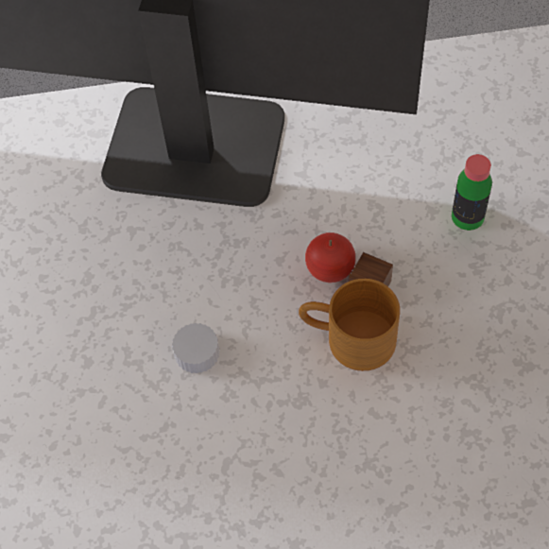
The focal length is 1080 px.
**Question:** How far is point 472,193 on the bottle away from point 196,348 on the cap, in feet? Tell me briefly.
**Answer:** Just about 1.2 feet.

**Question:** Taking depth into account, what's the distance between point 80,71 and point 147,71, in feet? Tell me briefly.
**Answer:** Roughly 0.3 feet in a straight line.

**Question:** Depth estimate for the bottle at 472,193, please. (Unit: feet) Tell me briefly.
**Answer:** 4.2 feet, roughly.

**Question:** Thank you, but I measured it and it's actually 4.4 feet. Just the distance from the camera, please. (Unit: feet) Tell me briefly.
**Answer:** The camera is 4.4 feet from the bottle at 472,193.

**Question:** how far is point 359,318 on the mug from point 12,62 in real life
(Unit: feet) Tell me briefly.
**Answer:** 1.8 feet

